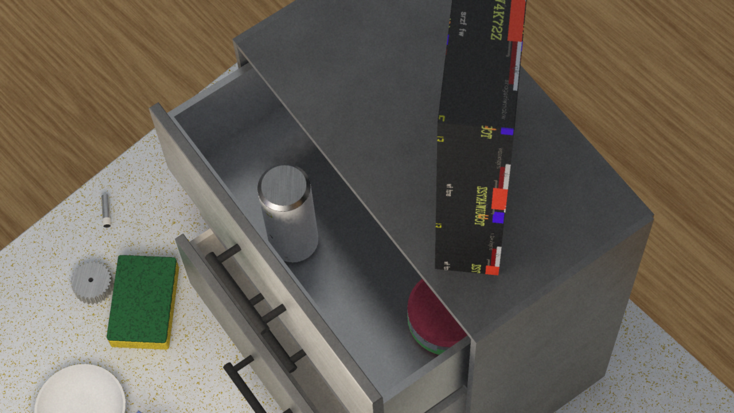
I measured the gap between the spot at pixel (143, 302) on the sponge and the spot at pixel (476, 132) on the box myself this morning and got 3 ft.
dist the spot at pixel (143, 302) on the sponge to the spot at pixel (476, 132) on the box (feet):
3
